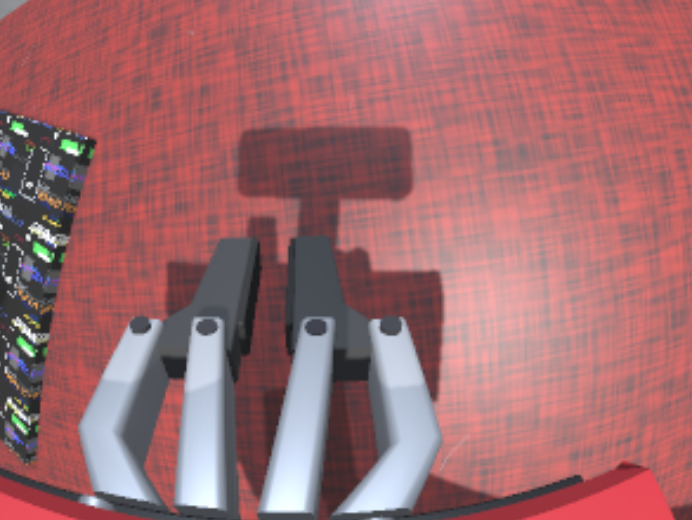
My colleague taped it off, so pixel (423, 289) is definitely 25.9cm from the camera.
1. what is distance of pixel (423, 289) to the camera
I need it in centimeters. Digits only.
25.9
